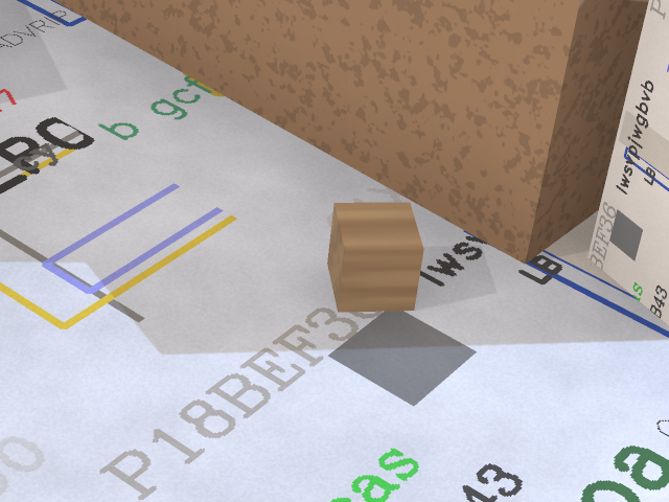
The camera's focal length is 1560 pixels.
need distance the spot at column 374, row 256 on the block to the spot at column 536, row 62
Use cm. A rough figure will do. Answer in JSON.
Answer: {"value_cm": 6}
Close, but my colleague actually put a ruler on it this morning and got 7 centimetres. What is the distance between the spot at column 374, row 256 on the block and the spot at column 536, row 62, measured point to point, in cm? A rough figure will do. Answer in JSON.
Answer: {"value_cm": 7}
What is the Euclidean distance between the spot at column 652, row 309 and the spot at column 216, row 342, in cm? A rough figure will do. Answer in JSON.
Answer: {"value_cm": 13}
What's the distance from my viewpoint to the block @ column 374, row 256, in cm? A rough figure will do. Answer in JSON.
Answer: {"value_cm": 43}
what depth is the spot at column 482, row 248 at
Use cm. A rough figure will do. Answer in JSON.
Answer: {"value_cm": 47}
